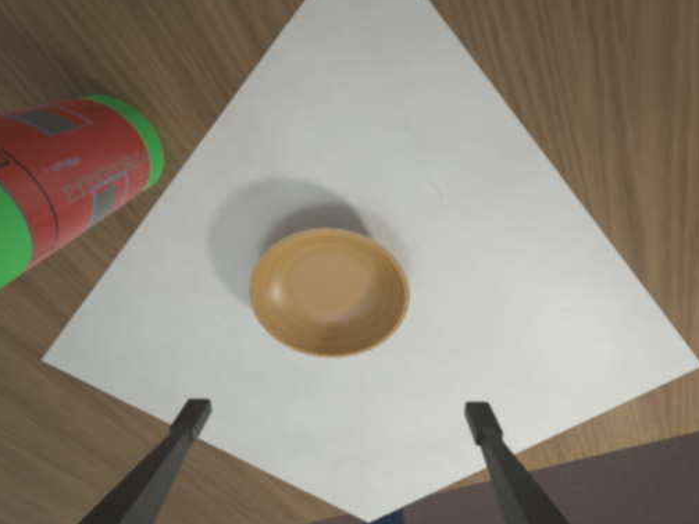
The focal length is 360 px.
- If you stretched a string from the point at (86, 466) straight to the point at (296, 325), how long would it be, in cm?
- About 30.9 cm
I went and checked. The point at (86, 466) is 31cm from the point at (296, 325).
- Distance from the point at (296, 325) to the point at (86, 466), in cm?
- 31 cm
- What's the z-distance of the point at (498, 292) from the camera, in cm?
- About 25 cm
